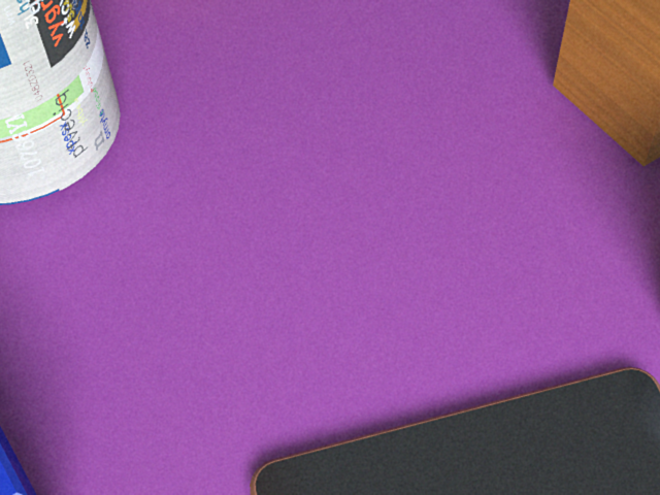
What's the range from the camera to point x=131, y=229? 41.4 cm
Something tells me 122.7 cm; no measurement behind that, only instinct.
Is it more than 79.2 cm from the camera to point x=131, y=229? Nope
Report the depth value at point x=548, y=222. 41 cm
